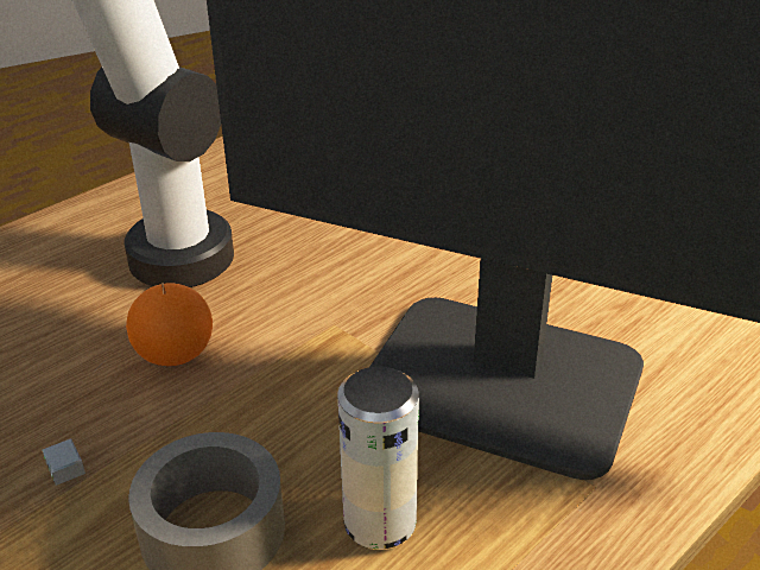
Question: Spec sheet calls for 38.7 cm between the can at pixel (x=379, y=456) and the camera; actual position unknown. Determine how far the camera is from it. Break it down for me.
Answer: True size ≈ 5.1 cm
Edge pixels: (341, 458), (417, 458)
Apparent size = 417 − 341 = 76 px
Focal length ≈ 940 px
Distance from the camera = focal length × true size / apparent size = 940 × 5.1 / 76 = 63.1 cm
